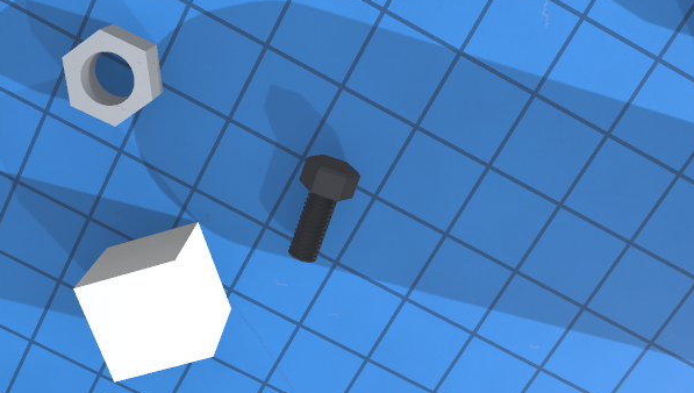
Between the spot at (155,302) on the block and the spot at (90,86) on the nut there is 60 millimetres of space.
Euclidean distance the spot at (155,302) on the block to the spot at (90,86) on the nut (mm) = 60
